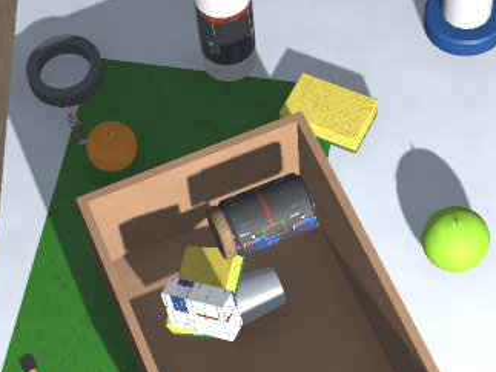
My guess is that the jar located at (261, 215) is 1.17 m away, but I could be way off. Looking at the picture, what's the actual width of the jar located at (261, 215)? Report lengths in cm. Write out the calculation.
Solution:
Depth ≈ 180.3 cm
Edges: (251, 189), (273, 244)
Apparent size = √((273 − 251)² + (244 − 189)²) = 59 px
Focal length ≈ 1500 px
Real size = depth × apparent size ÷ focal length = 180.3 × 59 ÷ 1500 = 7.1 cm
